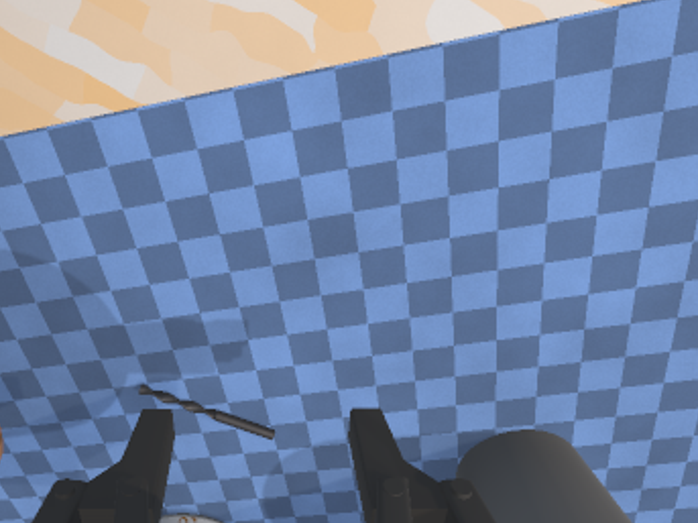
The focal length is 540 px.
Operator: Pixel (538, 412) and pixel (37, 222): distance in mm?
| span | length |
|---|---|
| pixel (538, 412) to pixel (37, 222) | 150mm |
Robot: You said it's 150mm.
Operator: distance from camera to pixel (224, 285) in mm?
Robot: The depth is 139mm.
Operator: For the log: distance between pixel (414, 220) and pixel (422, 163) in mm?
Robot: Straight line: 14mm.
